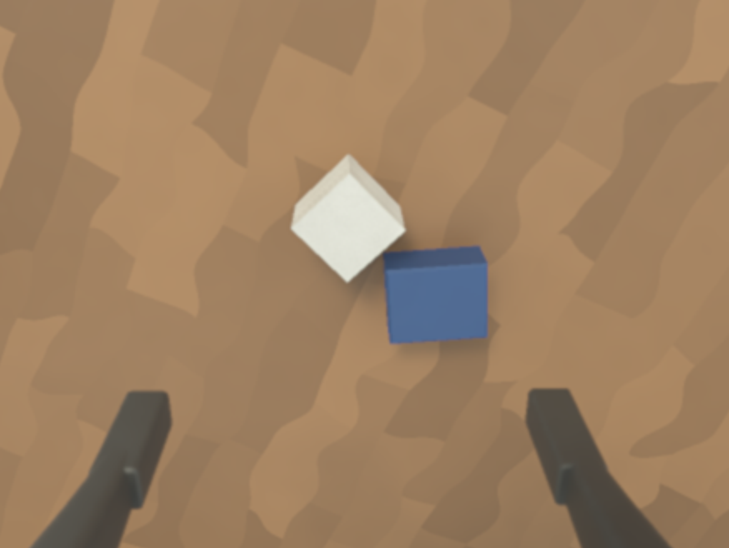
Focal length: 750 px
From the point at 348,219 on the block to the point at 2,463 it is 20.3 cm.
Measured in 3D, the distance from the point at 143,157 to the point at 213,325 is 7.4 cm.
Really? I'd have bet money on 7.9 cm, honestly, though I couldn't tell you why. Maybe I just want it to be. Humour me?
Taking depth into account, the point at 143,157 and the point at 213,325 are 7.4 cm apart.
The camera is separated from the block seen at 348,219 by 26.8 cm.
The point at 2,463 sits 33.8 cm from the camera.
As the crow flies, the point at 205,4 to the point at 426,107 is 8.6 cm.
